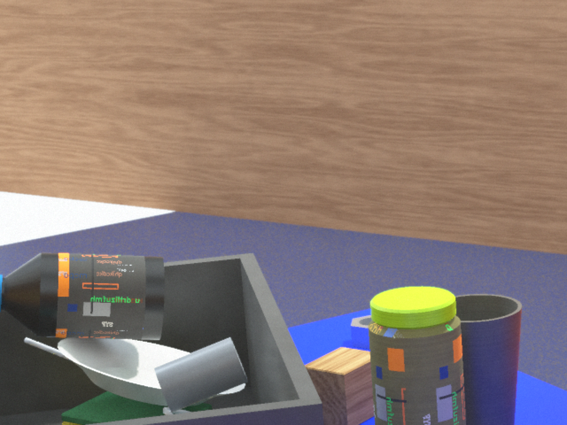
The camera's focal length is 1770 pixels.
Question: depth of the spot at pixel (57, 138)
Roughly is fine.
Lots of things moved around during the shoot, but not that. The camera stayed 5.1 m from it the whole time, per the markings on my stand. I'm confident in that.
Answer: 5.1 m

